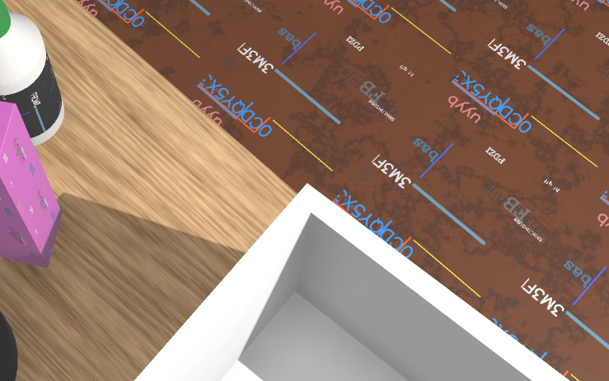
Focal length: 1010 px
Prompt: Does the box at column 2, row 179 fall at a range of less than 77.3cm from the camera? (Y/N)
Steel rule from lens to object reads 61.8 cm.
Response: Y

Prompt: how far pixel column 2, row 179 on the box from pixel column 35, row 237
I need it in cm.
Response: About 11.1cm

